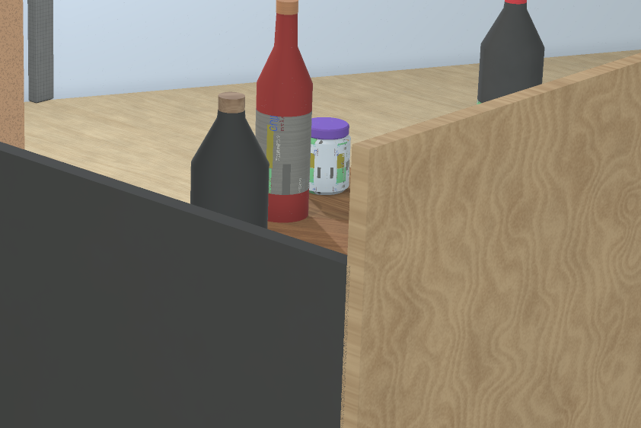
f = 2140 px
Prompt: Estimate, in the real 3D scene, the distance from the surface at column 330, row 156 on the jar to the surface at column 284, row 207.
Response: Roughly 0.15 m in a straight line.

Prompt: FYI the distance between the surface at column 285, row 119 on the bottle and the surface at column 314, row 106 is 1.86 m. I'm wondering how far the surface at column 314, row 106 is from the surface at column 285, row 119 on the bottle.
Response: The stated value is 1.86 m.

